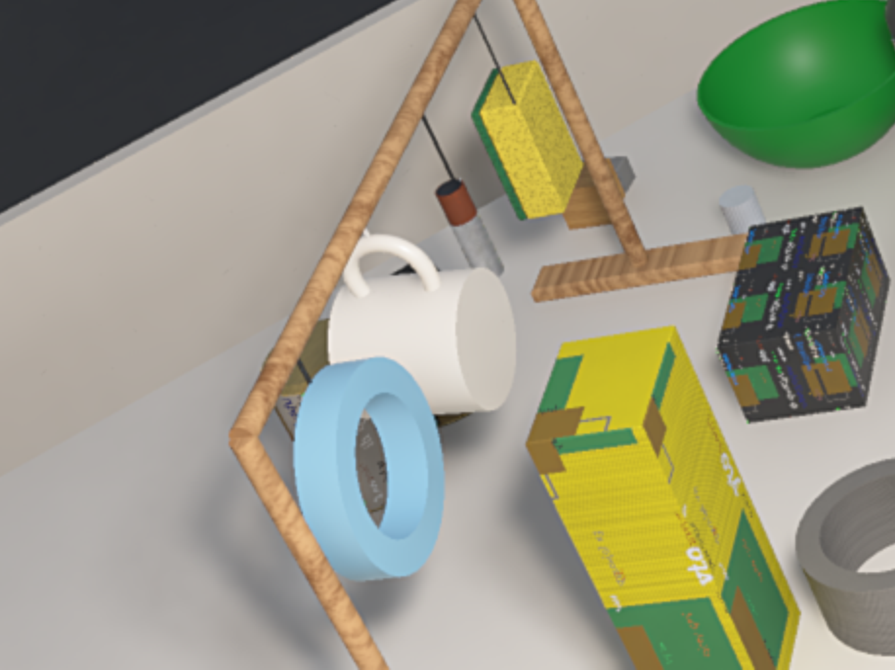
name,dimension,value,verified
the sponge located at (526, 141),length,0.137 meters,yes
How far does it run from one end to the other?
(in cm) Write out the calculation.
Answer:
Actual span ~ 13.7 cm (your figure)
Answer: 13.7 cm
